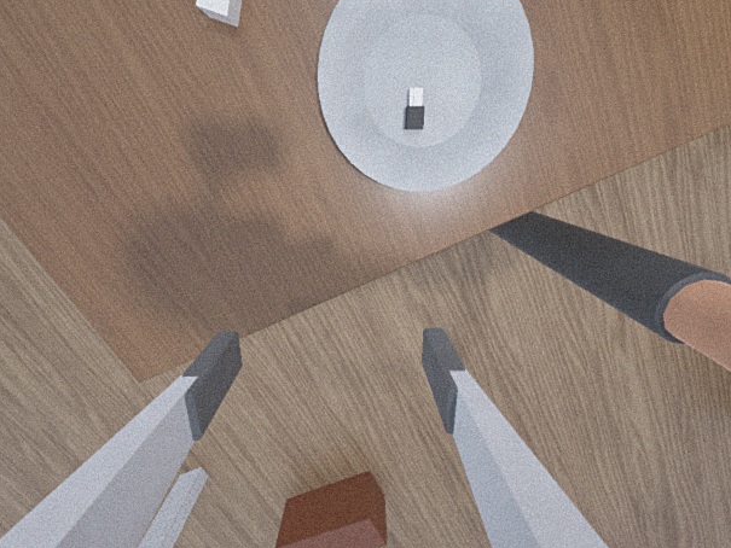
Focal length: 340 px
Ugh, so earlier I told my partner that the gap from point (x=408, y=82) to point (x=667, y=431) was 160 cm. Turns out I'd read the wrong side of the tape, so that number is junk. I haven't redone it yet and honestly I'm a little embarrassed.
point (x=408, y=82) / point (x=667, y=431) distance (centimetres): 188.1
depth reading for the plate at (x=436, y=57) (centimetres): 31.7
